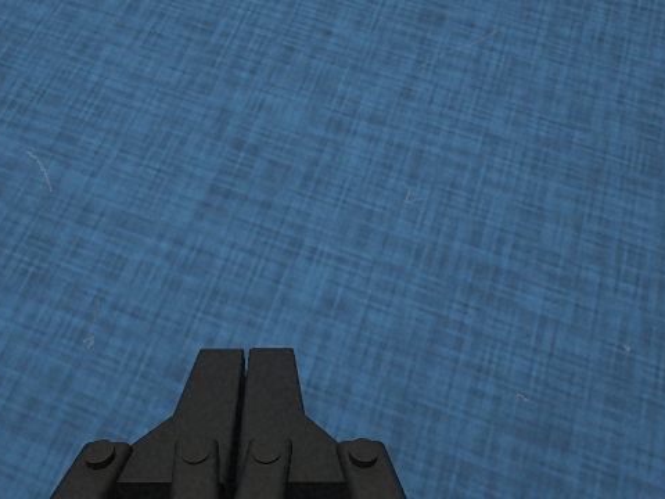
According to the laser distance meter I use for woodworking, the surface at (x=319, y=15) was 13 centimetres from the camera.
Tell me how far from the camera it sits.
13 centimetres.
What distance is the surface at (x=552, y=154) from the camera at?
12 centimetres.
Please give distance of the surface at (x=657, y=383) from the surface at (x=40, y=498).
12 centimetres.
